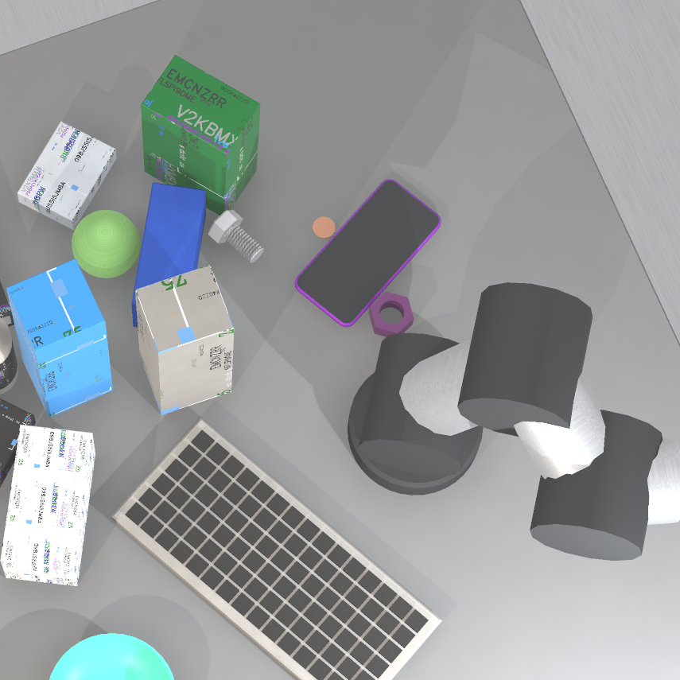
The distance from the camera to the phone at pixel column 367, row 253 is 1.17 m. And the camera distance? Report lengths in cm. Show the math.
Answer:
Distance from the camera ≈ 117.0 cm (given)
No estimate is needed, so the answer is 117.0 cm.
